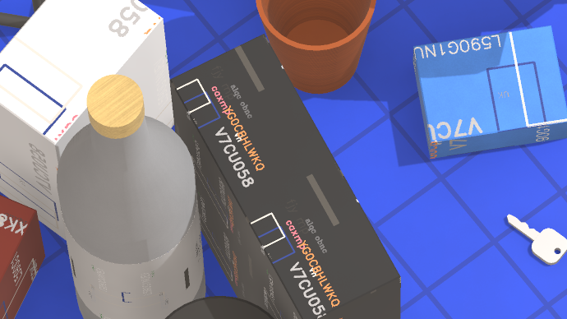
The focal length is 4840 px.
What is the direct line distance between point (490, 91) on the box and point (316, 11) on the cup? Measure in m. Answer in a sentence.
The distance is about 0.12 m.
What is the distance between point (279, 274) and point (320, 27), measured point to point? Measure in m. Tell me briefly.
approx 0.29 m
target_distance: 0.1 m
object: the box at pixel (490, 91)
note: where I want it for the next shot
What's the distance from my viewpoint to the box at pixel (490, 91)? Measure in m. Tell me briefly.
Looks like 2.85 m.
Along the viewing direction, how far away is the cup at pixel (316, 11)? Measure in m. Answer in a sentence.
The cup at pixel (316, 11) sits about 2.88 m away.
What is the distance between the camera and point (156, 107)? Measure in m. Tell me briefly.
About 2.82 m.
